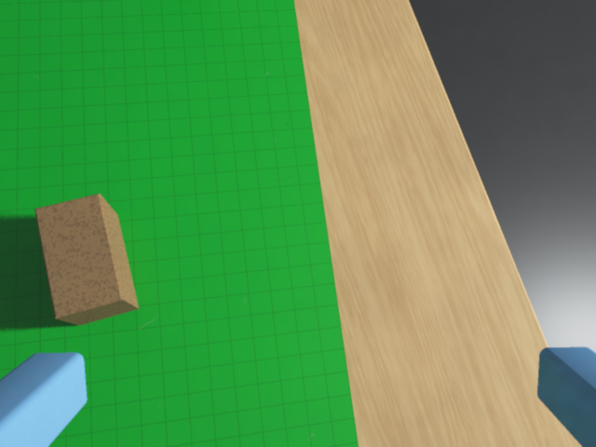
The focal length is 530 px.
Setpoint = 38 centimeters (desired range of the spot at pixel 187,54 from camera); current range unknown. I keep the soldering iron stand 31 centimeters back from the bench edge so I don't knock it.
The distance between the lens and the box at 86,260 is 28 centimeters.
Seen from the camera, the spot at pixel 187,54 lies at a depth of 37 centimeters.
